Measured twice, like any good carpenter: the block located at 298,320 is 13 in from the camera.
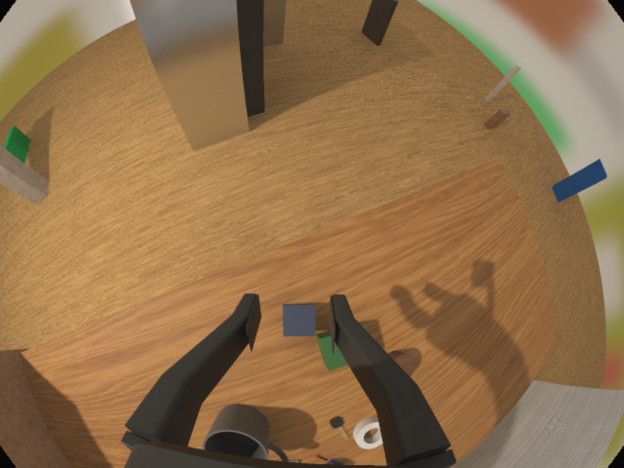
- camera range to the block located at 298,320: 13 in
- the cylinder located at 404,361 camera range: 13.4 in
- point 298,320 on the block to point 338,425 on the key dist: 9.1 in
